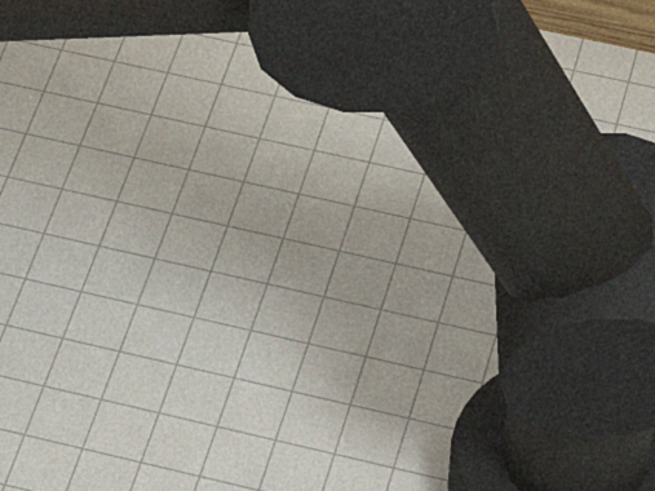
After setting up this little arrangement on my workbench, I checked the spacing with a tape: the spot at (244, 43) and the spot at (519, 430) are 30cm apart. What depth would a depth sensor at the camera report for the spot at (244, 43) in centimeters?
It's 139.9 centimeters away.
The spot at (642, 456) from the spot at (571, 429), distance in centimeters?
I get 7.4 centimeters.
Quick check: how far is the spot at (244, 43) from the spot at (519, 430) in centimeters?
30 centimeters, as you mentioned.
